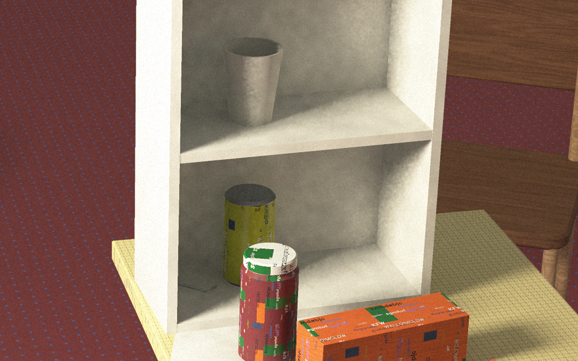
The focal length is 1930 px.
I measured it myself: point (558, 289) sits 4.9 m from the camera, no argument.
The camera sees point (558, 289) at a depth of 4.9 m.
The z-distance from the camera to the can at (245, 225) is 2.97 m.
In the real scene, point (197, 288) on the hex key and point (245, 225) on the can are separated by 0.13 m, point to point.
